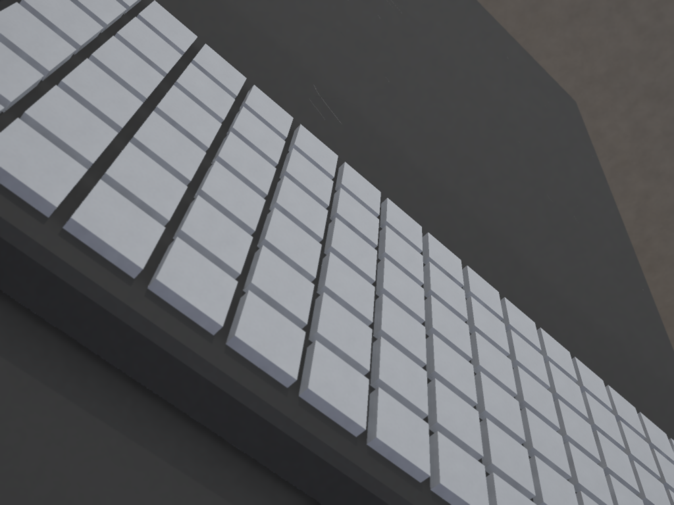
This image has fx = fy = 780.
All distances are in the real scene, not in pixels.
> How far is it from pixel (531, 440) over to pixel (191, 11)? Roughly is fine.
8 inches.
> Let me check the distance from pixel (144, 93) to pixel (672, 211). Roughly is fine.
131 inches.
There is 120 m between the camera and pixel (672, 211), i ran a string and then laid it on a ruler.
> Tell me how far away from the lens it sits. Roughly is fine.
About 125 inches, going by the photo. Is 120 m a typo?
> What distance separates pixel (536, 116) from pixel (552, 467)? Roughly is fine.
21 inches.
